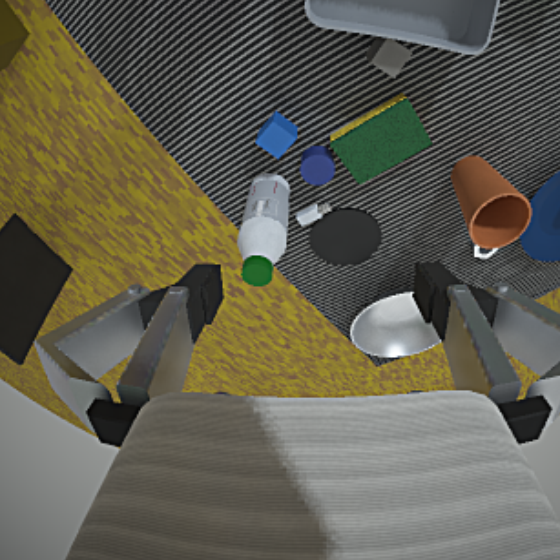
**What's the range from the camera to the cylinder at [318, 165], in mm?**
401 millimetres

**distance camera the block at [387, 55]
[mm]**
291 millimetres

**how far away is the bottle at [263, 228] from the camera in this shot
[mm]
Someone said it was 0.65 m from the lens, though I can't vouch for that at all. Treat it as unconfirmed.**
368 millimetres

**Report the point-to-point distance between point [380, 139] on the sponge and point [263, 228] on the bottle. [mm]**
160 millimetres

